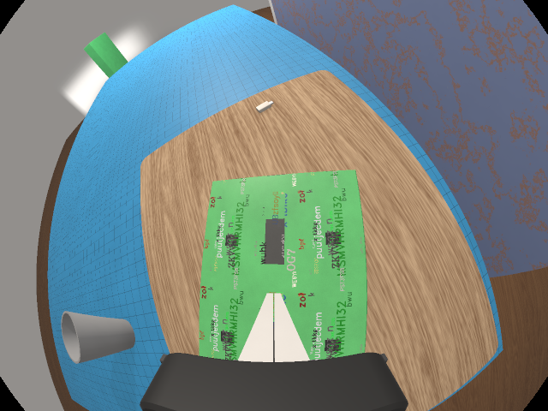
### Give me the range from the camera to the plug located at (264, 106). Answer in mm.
302 millimeters

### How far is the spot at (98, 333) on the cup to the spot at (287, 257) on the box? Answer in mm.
274 millimeters

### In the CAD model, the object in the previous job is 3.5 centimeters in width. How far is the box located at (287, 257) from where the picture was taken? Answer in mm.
183 millimeters

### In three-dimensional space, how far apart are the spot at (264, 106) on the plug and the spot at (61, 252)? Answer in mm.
684 millimeters

